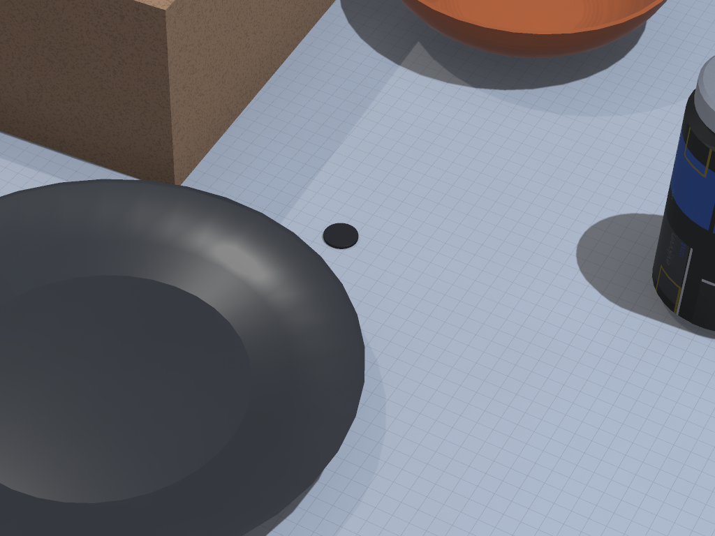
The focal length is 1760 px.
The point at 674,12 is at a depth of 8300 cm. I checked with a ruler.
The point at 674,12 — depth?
It looks closer to 108.9 cm, so I'd double-check that 8300 cm.
